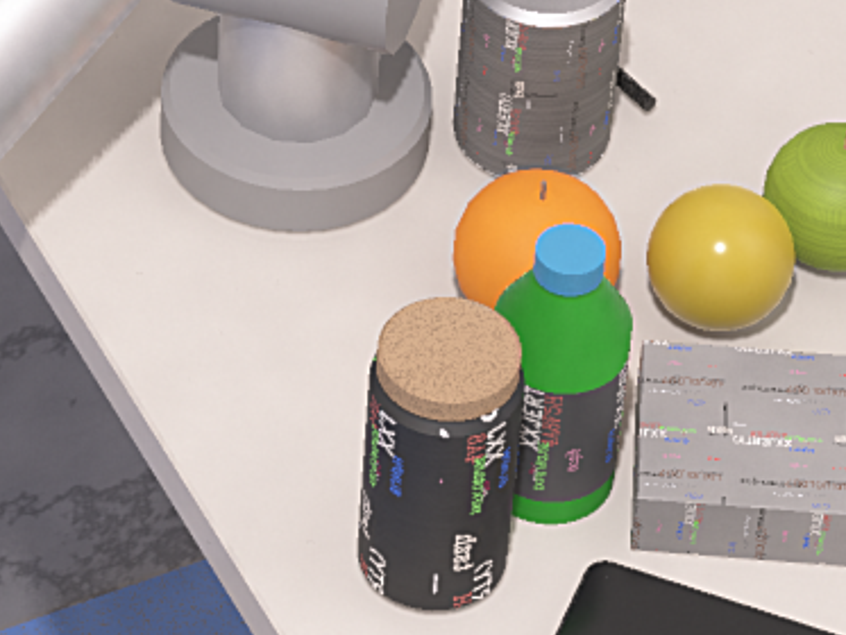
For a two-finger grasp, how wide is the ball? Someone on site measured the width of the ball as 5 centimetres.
Based on your figure, 5 centimetres.

